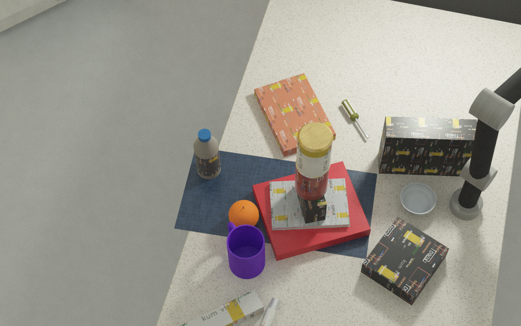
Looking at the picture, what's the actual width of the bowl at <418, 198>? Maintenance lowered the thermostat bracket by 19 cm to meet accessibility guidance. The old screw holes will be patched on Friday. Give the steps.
Depth ≈ 202.2 cm
Opposite edges: (405, 186), (430, 211)
Size in pixels = √((430 − 405)² + (211 − 186)²) = 35 px
Focal length ≈ 840 px
True size = depth × size in pixels ÷ focal length = 202.2 × 35 ÷ 840 = 8.4 cm
